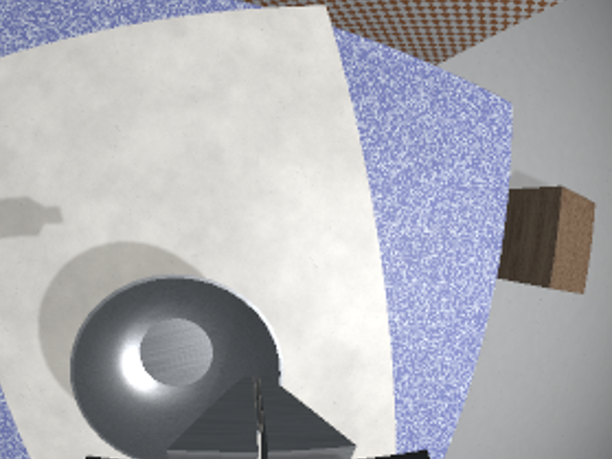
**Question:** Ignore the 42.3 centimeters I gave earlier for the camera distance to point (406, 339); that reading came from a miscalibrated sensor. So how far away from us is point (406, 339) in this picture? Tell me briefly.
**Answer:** The camera is separated from point (406, 339) by 44.5 centimeters.

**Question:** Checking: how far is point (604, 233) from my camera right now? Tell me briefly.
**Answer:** Point (604, 233) is at a depth of 198.1 centimeters.

